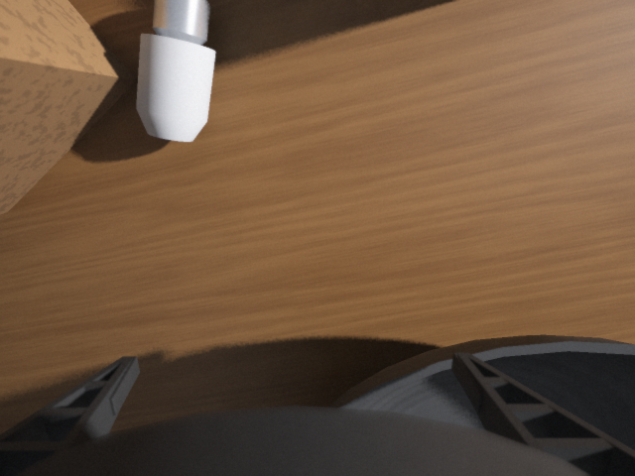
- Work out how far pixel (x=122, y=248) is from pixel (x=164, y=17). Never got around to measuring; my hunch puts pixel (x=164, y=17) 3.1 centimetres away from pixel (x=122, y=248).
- 8.4 centimetres
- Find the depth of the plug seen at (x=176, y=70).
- 10.3 centimetres
